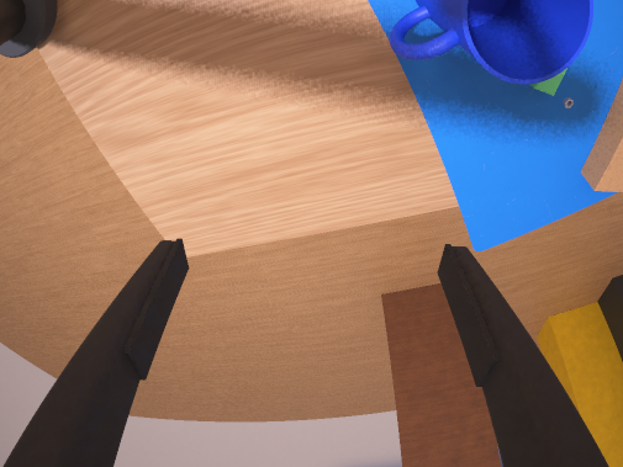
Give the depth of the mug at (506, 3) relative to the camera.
21.6 cm
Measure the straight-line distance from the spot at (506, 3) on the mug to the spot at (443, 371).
172.4 cm
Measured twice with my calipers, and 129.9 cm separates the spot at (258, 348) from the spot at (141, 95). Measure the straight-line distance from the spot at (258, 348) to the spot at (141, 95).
129.9 cm
